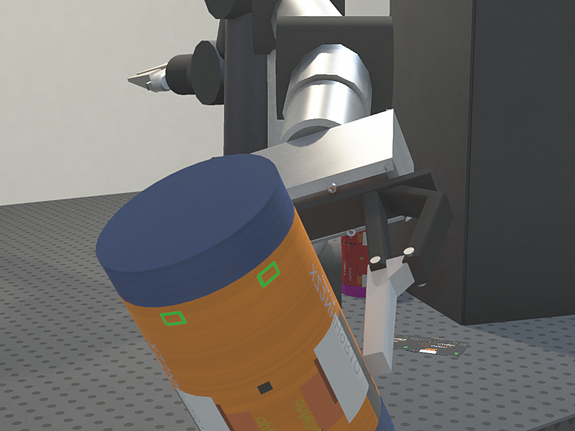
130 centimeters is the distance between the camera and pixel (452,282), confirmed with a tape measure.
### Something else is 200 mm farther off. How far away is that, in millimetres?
That would be 1500 mm.

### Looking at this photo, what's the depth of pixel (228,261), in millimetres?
The depth is 331 mm.

